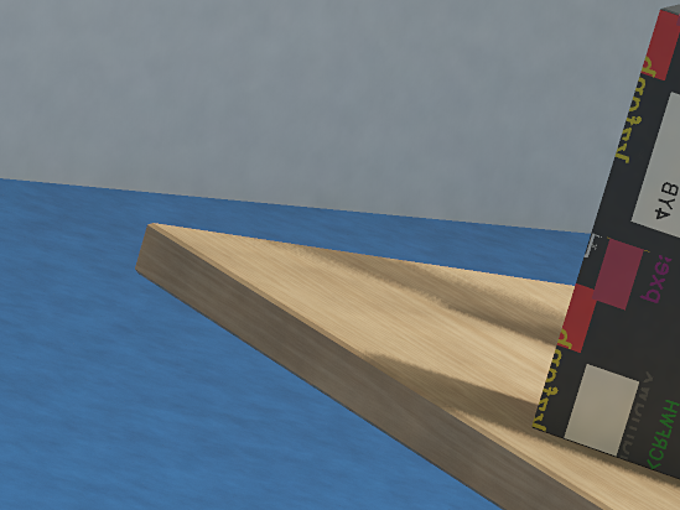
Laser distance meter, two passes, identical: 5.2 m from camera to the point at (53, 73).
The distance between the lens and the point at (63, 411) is 4 m.
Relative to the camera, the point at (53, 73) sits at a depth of 5.2 m.
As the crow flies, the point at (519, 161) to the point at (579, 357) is 4.4 m.
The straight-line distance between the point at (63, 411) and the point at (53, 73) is 1.3 m.
